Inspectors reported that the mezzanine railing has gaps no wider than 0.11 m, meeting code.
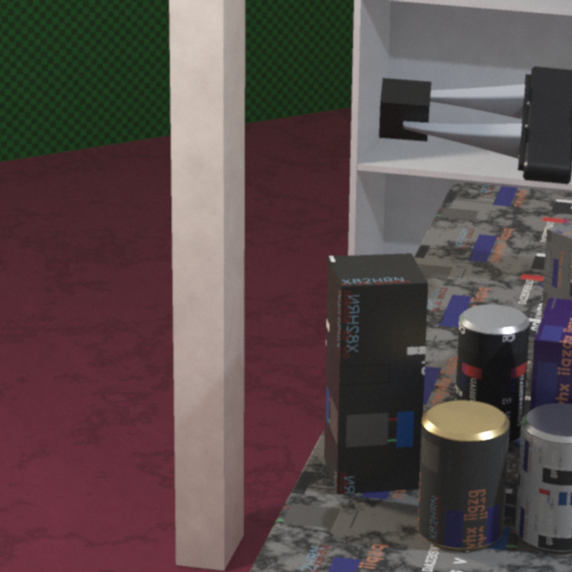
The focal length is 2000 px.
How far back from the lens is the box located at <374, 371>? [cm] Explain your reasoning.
True span ~ 21.2 cm
Edge pixels: (373, 491), (378, 254)
Apparent span = sqrt((378 - 373)**2 + (491 - 254)**2) = 237 px
Distance from the camera = focal length * true span / apparent span = 2000 * 21.2 / 237 = 178.9 cm
